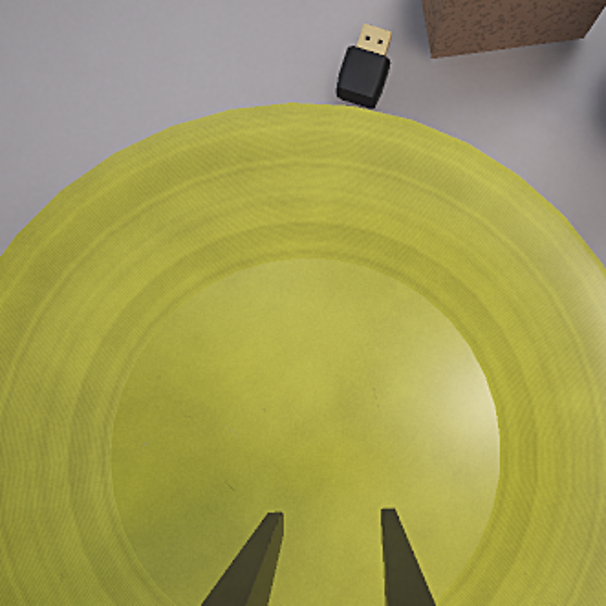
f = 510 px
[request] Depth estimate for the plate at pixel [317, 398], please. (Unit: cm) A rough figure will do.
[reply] Maybe 20 centimeters.
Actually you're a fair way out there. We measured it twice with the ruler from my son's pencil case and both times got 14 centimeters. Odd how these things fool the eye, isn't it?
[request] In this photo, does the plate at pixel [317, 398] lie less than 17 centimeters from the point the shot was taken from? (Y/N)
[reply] Y
